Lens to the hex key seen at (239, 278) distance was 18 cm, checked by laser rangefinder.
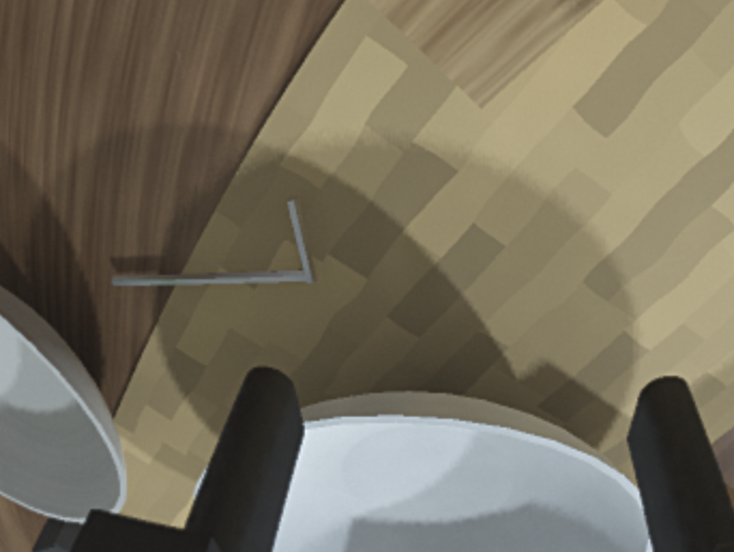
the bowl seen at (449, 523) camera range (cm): 24
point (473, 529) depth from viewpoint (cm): 24
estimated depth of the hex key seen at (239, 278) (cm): 18
